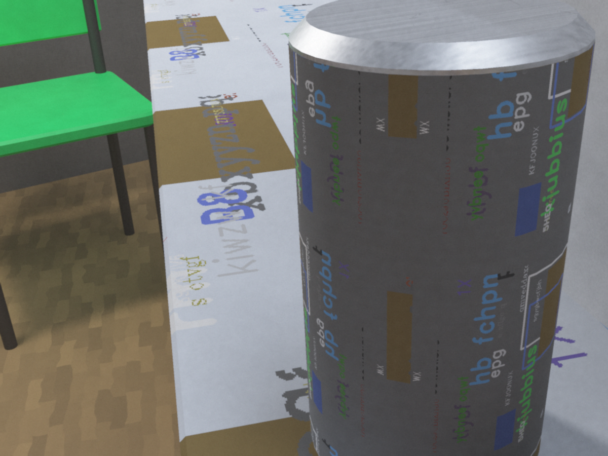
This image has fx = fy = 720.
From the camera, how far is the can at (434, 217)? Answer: About 145 millimetres.
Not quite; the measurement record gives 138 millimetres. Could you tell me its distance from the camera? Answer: 138 millimetres.
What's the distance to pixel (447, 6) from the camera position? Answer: About 155 millimetres.
